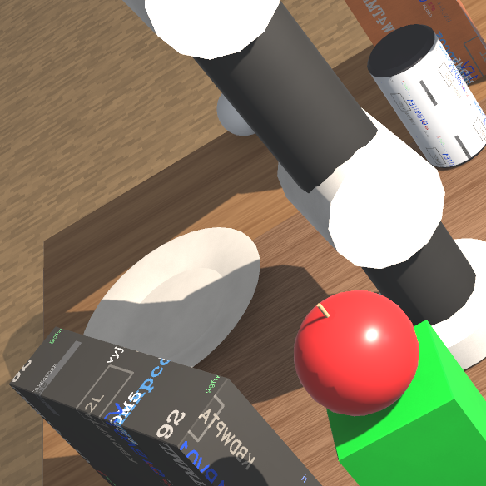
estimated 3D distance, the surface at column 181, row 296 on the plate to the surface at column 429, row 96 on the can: 0.32 m
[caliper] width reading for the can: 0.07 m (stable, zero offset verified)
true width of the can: 0.07 m
